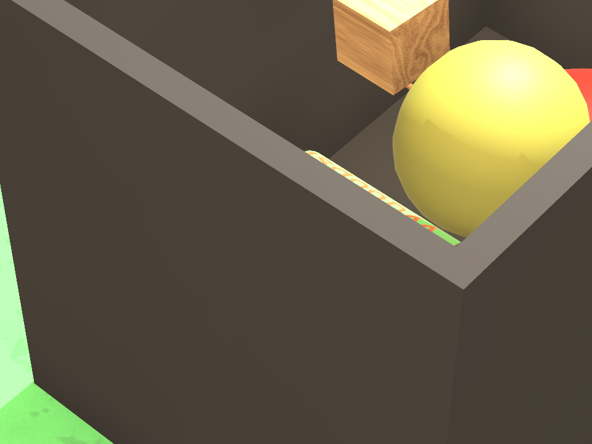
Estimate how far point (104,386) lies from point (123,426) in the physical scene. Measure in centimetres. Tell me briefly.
Just about 2 cm.
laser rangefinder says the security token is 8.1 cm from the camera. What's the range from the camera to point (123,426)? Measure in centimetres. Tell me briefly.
Point (123,426) sits about 71.8 cm away.
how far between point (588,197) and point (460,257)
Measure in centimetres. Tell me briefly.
5.6 cm
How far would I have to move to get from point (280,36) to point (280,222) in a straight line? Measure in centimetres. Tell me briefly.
21 cm or so.
